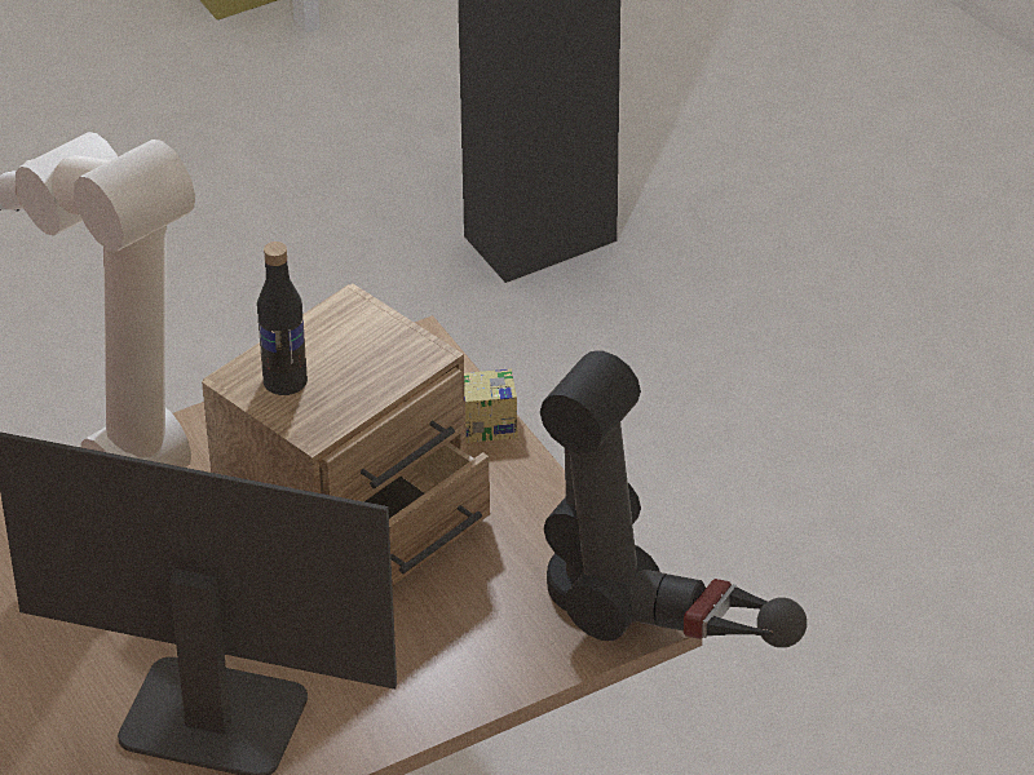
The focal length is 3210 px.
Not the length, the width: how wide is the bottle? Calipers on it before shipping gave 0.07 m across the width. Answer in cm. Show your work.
Physical span: about 7.0 cm (as stated)
Answer: 7.0 cm
